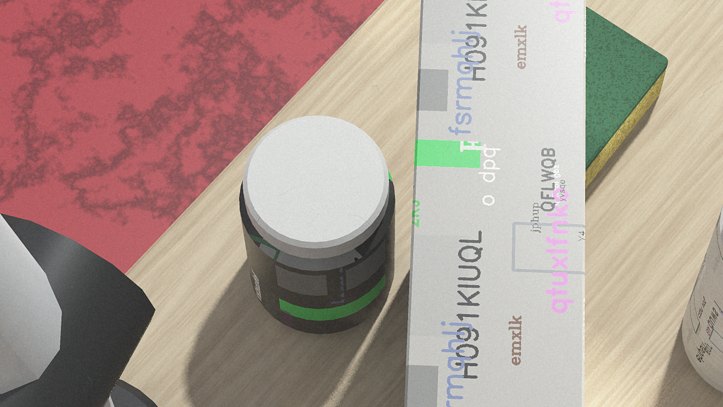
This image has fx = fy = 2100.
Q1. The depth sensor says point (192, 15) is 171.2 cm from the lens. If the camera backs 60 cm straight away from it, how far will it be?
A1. Going by the figure you gave, it's 231.2 cm.

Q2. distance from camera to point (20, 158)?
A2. 166.1 cm from the camera.

